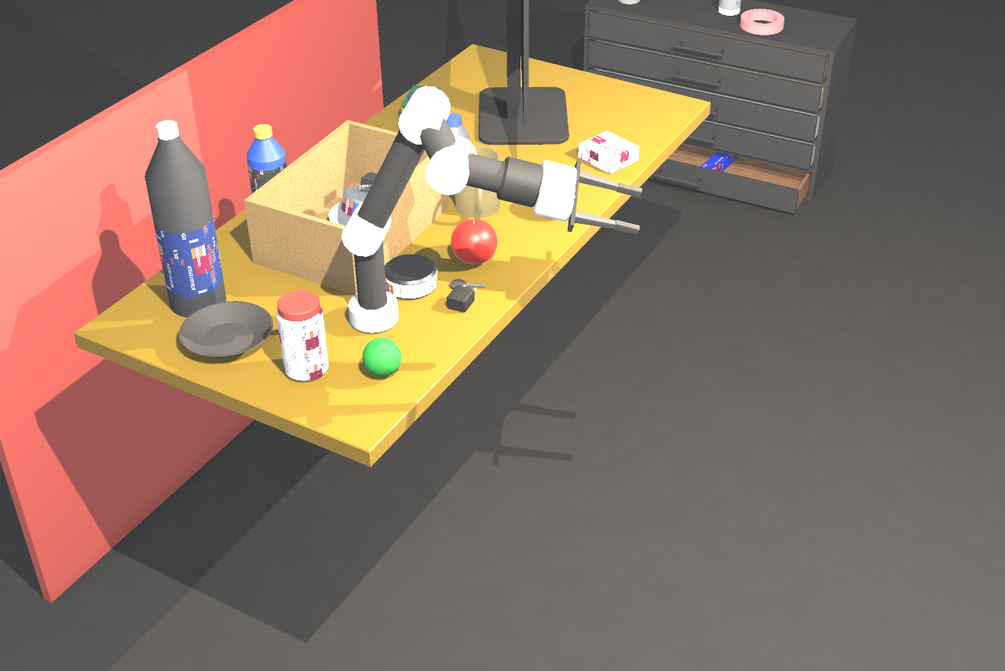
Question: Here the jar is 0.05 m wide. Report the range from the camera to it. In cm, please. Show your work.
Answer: Actual size = 5.0 cm (given)
Endpoints: (279, 338), (324, 332)
Apparent size = sqrt((324 - 279)^2 + (338 - 332)^2) = 45 px
Focal length ≈ 1340 px
Distance = focal length * actual size / apparent size = 1340 * 5.0 / 45 = 148.9 cm
